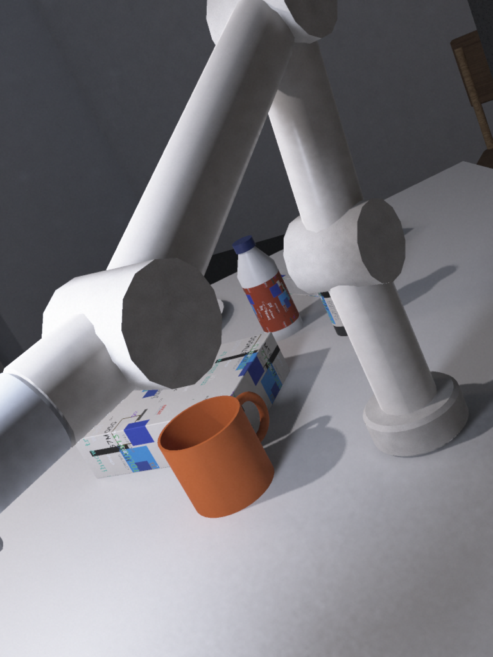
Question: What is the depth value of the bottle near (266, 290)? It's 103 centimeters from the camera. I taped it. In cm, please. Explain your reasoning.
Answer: Depth ≈ 103.0 cm (your figure)
Answer: 103.0 cm
